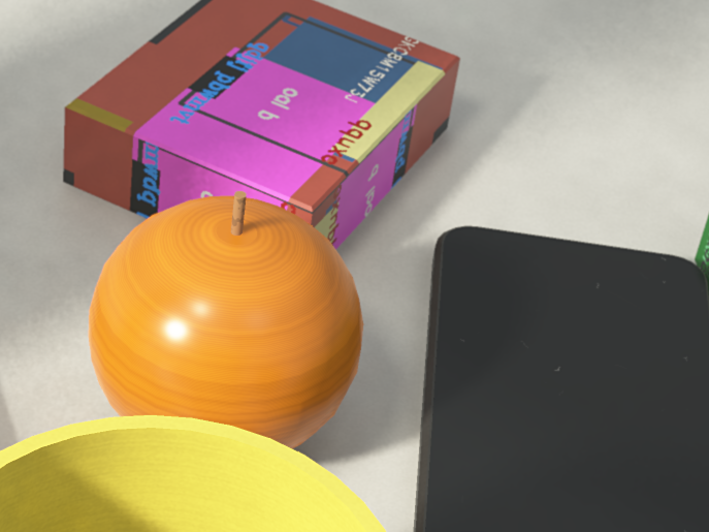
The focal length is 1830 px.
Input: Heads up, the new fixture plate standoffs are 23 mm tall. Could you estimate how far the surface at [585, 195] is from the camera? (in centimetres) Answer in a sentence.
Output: Relative to the camera, the surface at [585, 195] sits at a depth of 51.6 centimetres.
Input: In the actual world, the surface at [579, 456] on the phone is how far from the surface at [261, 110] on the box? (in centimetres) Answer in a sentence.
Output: Taking depth into account, the surface at [579, 456] on the phone and the surface at [261, 110] on the box are 13 centimetres apart.
